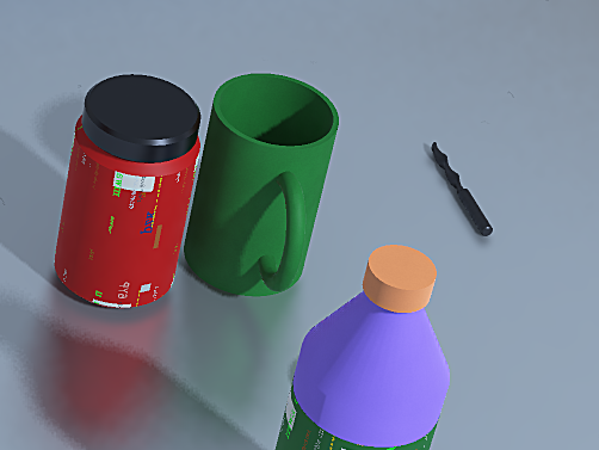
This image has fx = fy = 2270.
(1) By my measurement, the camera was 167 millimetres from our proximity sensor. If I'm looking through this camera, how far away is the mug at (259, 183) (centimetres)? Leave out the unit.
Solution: 118.5
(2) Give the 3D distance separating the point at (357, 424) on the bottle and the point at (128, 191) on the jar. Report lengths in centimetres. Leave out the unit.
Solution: 22.2
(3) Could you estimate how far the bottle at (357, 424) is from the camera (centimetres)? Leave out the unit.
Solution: 98.7
